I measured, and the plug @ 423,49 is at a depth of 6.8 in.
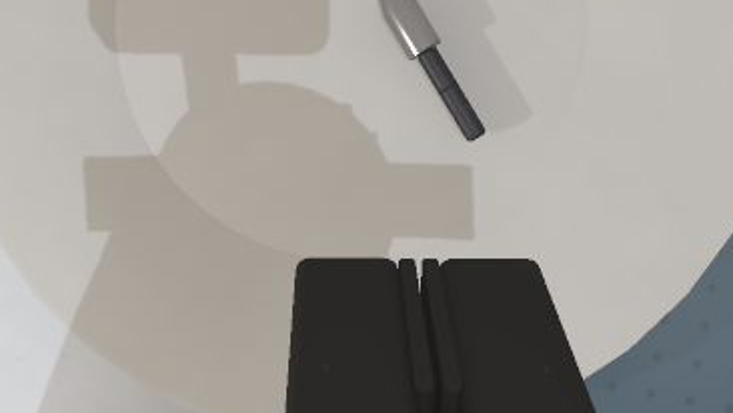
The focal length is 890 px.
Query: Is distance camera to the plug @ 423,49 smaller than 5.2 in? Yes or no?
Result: No
